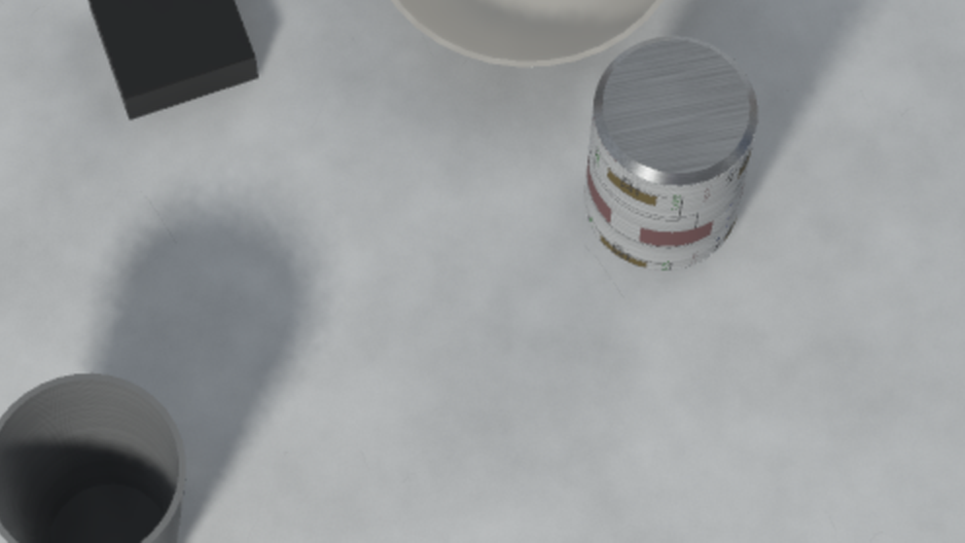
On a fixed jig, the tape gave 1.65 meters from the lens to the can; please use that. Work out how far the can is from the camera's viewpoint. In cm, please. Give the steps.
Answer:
Depth ≈ 165.0 cm (given)
Answer: 165.0 cm
